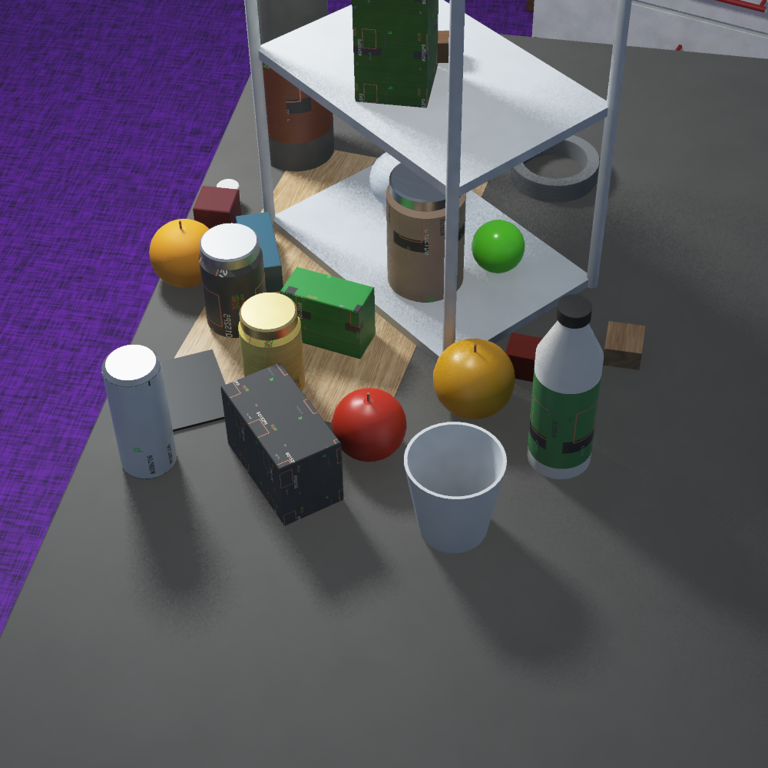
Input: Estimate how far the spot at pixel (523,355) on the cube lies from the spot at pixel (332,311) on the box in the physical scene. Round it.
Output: Around 19 cm, point to point.
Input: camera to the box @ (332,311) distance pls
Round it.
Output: About 148 cm.
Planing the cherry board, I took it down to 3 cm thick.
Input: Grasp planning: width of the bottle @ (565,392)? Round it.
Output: About 6 cm across.
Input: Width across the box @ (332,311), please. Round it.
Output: It measures about 9 cm.
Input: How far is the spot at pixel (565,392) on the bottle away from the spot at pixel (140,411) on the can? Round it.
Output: It comes to 38 cm.
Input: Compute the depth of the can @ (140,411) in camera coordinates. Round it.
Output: It's 133 cm away.
